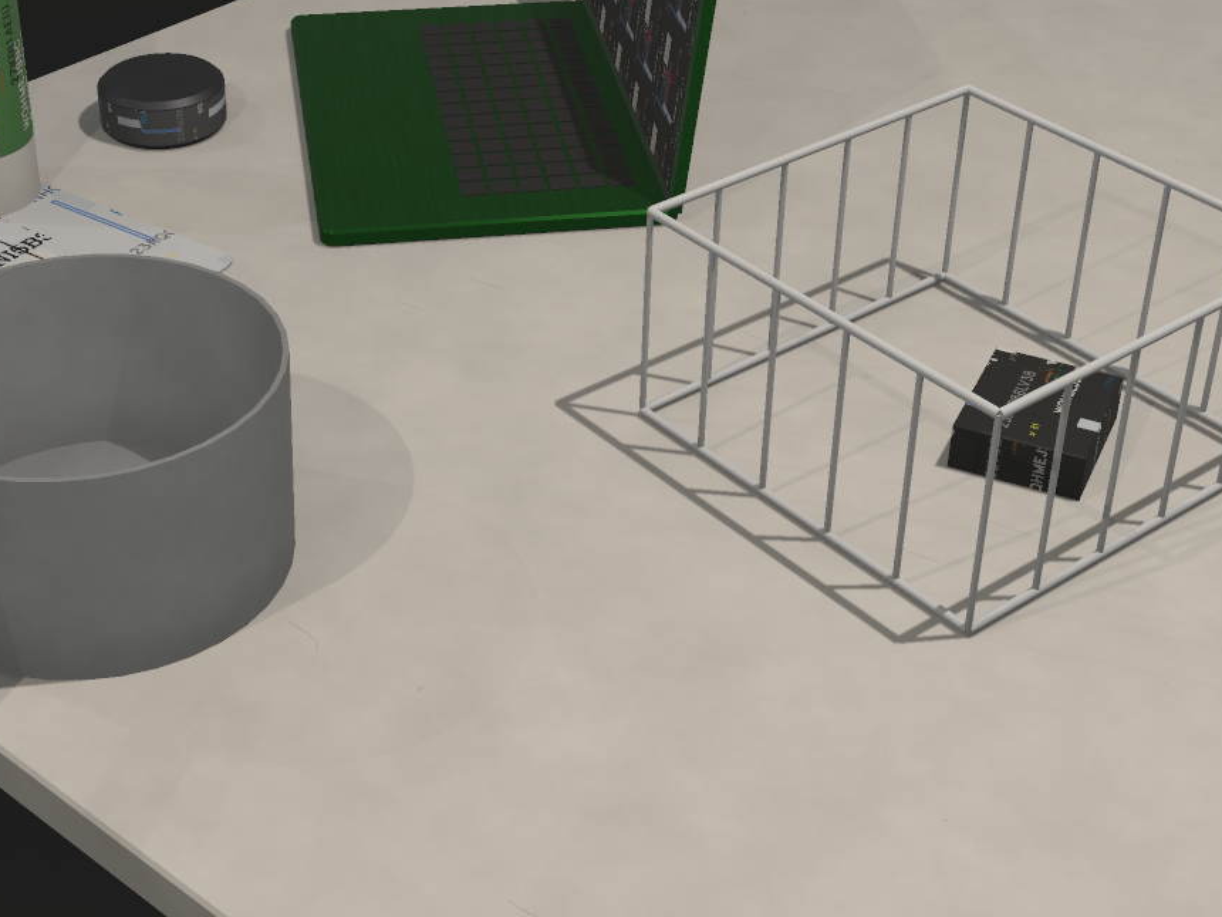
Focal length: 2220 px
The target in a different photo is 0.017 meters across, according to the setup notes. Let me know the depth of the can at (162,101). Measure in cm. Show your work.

True span ≈ 8.2 cm
Opposite edges: (100, 107), (224, 94)
Apparent span = sqrt((224 - 100)^2 + (107 - 94)^2) = 125 px
Distance = focal length * true span / apparent span = 2220 * 8.2 / 125 = 145.6 cm
